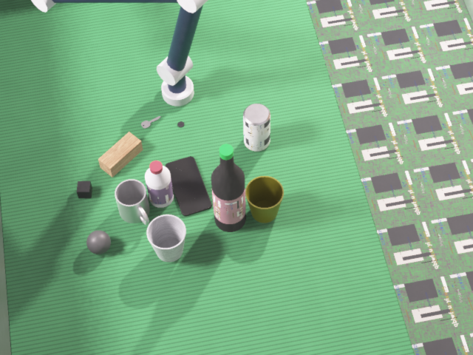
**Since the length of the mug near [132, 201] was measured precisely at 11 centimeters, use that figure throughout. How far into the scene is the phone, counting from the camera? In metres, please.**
roughly 2.4 metres

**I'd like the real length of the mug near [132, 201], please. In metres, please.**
0.11 metres

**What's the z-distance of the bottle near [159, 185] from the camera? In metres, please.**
roughly 2.3 metres

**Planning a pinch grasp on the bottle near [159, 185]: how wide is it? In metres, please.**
roughly 0.06 metres

